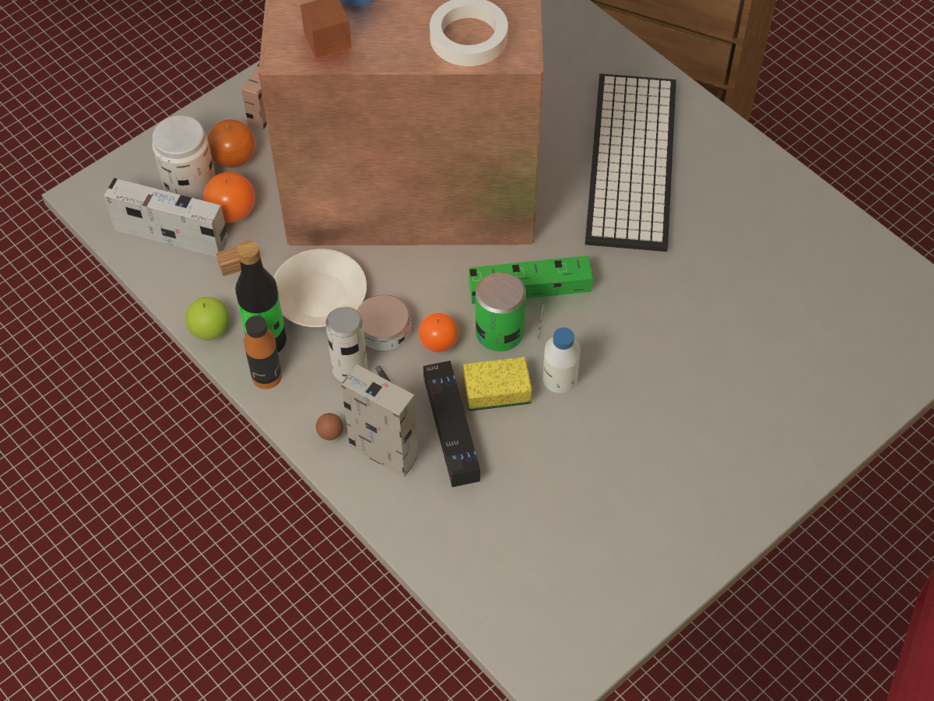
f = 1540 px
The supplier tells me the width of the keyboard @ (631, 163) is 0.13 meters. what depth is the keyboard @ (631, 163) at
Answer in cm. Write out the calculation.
Actual size = 13.0 cm, as given
Endpoints: (592, 159), (671, 165)
Apparent size = √((671 − 592)² + (165 − 159)²) = 79 px
Distance from the camera = focal length × actual size ÷ apparent size = 1540 × 13.0 ÷ 79 = 253.4 cm
